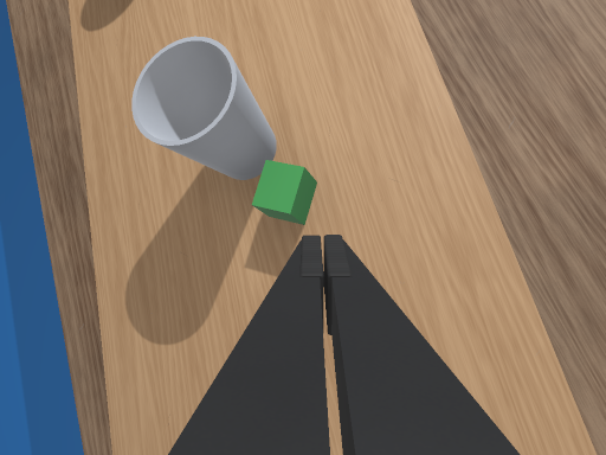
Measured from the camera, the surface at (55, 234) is 39.3 cm away.
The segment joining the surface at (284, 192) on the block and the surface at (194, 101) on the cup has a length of 9.6 cm.
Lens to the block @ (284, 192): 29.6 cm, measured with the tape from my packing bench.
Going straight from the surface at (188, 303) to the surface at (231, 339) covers 4.5 cm.
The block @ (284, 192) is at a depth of 29.6 cm.
